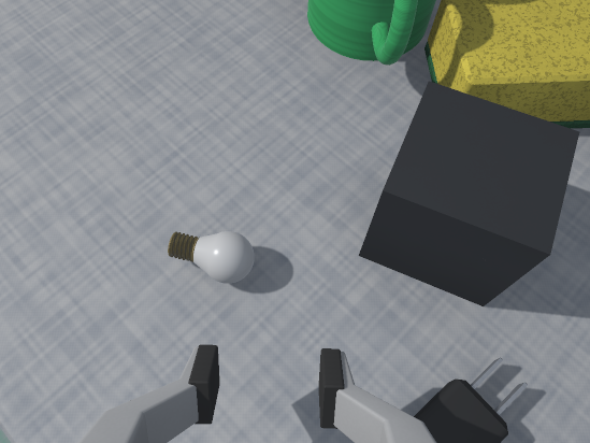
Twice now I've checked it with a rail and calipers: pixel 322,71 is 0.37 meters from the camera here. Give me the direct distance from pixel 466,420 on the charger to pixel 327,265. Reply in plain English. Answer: It comes to 0.113 meters.
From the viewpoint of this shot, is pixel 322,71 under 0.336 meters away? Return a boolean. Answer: False
